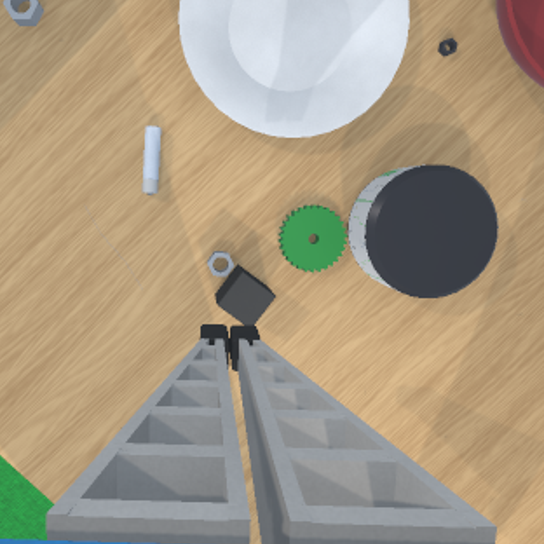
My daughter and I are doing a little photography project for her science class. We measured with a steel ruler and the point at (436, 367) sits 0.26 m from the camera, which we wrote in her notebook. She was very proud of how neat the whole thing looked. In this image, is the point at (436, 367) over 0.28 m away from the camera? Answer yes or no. No
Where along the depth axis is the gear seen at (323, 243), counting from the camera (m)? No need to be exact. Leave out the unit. 0.22
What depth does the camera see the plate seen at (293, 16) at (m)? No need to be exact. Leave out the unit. 0.2
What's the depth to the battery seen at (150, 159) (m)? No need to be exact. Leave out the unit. 0.19
